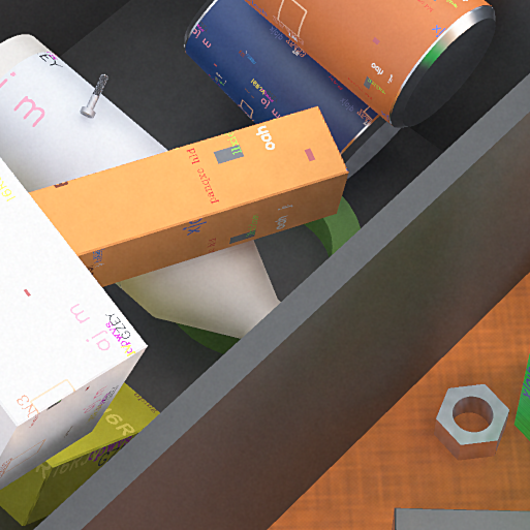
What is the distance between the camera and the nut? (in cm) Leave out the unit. 101.4
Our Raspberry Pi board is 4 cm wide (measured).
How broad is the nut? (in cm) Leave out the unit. 3.2
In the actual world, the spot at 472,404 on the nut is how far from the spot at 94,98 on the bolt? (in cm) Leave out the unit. 24.4
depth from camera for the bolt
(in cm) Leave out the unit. 99.6
